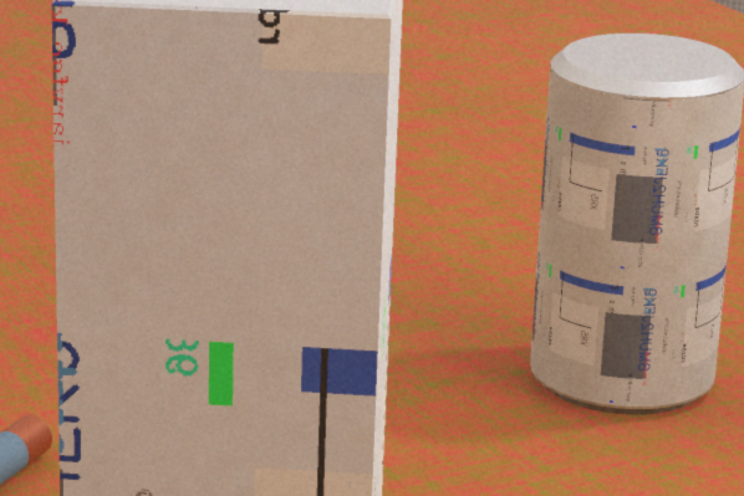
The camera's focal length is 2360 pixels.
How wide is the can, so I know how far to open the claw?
6.5cm.
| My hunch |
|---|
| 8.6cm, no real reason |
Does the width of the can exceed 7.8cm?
No.
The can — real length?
13.3cm.
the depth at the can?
79.7cm.
